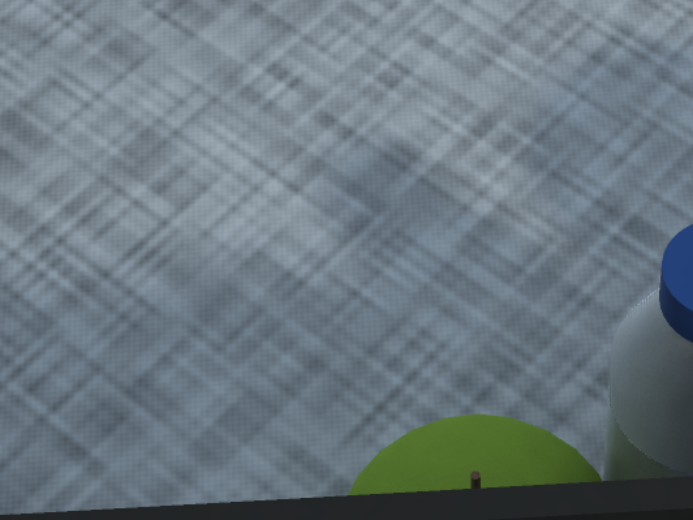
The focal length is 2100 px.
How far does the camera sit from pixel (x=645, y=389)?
52.6 cm

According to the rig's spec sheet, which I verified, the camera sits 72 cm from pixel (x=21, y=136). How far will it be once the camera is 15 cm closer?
57 cm

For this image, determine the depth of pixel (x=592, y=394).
64.4 cm

